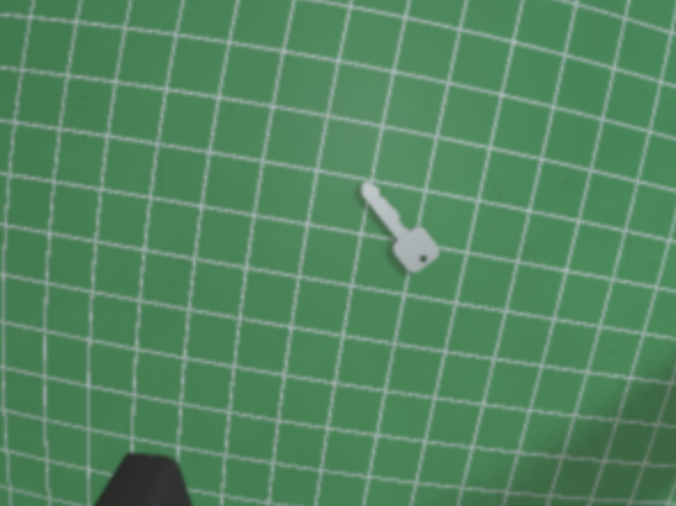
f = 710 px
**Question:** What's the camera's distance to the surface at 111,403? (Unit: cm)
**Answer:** 37 cm

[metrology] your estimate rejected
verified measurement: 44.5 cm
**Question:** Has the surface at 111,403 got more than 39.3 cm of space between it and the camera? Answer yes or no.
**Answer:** yes

